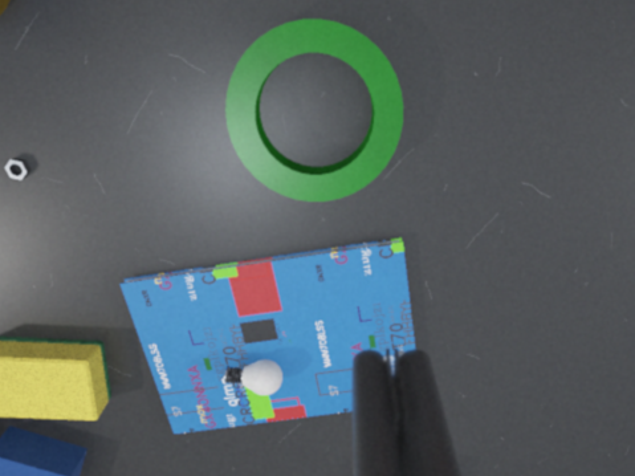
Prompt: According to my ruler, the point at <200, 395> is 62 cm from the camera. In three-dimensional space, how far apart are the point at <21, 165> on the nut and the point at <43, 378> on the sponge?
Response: The segment joining the point at <21, 165> on the nut and the point at <43, 378> on the sponge has a length of 22.7 cm.

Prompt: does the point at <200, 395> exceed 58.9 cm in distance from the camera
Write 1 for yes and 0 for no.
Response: 1

